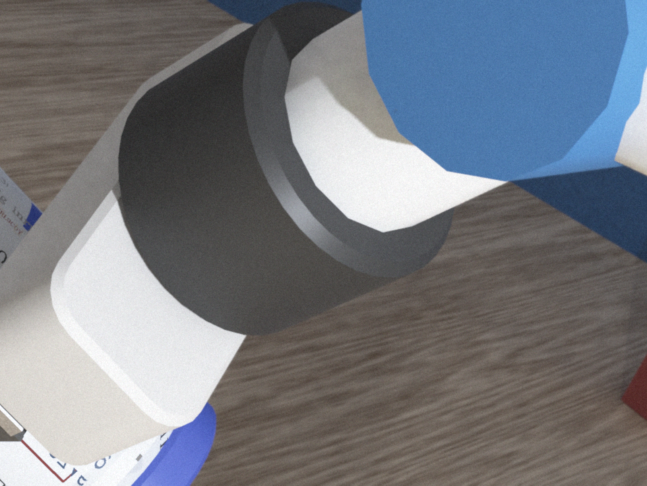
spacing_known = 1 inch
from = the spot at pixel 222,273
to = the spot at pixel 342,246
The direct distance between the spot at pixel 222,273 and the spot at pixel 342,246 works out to 1 inch.
